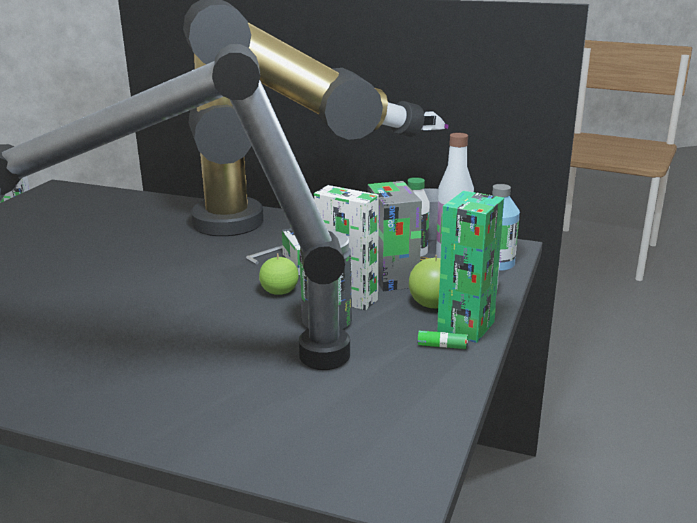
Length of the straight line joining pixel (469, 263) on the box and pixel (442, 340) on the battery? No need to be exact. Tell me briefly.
About 0.12 m apart.

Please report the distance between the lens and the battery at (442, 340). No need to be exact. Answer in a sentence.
I'd estimate 1.1 m.

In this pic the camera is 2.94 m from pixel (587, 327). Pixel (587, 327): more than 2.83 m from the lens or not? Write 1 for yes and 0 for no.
1

